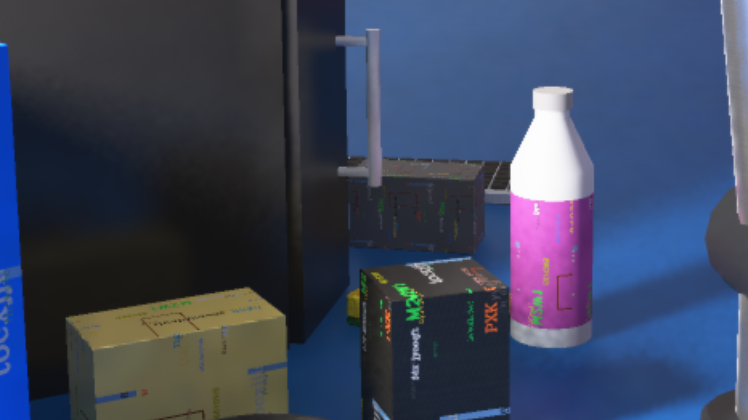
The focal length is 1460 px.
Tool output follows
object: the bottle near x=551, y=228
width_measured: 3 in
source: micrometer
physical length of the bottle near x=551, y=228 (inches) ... 9.7
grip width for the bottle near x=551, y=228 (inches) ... 3
